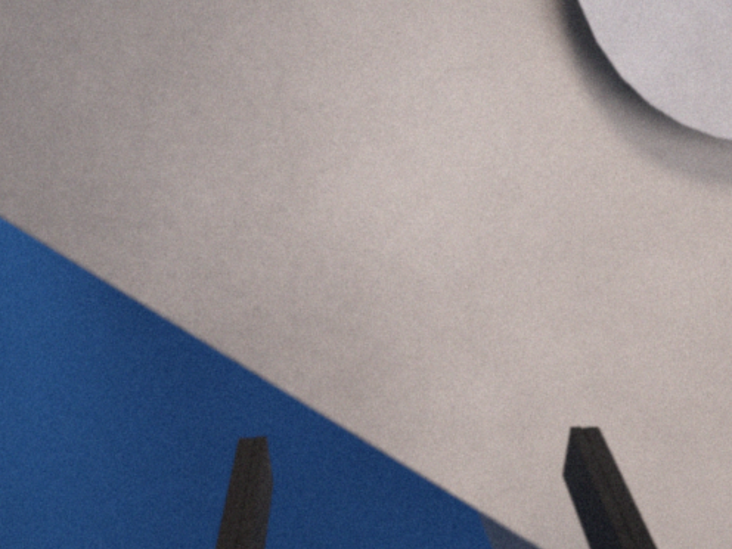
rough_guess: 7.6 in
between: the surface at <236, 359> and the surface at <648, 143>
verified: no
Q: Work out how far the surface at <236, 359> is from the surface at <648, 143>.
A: The distance from the surface at <236, 359> to the surface at <648, 143> is 6 in.
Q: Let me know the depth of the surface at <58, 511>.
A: Along the camera's viewing axis, the surface at <58, 511> is 44.7 in out.
